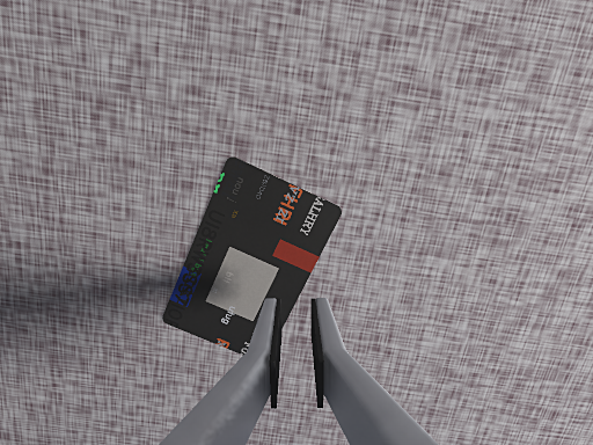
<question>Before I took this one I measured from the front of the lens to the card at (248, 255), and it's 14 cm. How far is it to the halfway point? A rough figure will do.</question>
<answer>7 cm</answer>
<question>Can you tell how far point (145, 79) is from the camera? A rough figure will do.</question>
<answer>12 cm</answer>
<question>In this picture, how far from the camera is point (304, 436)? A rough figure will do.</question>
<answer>16 cm</answer>
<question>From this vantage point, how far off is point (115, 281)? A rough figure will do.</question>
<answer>14 cm</answer>
